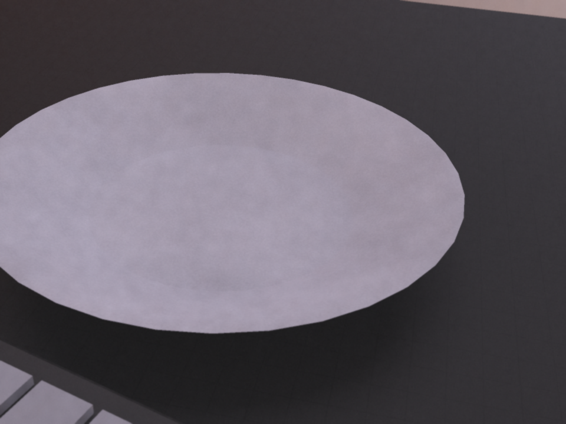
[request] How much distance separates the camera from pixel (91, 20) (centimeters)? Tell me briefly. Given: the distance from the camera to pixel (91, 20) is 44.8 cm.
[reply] It's 44.8 centimeters, as stated.
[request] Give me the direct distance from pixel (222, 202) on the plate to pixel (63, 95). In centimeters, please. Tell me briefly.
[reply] It comes to 12.8 centimeters.
